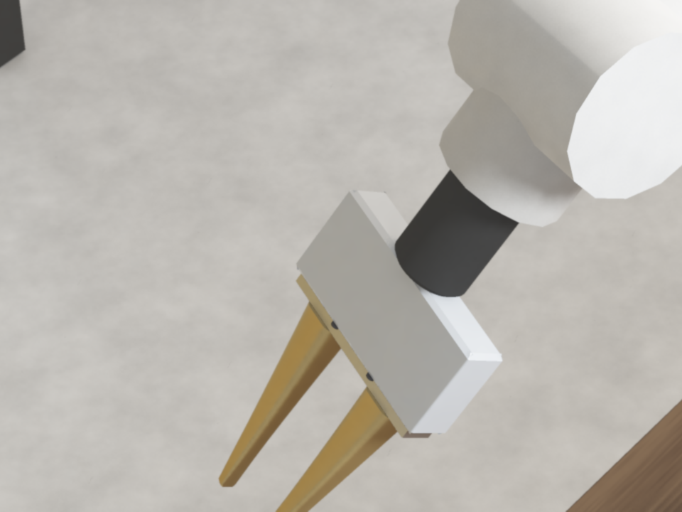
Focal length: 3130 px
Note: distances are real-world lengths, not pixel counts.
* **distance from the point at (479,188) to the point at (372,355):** 0.11 m.
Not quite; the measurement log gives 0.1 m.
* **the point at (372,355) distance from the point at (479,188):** 0.1 m.
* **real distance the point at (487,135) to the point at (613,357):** 1.29 m.
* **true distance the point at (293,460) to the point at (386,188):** 0.34 m.
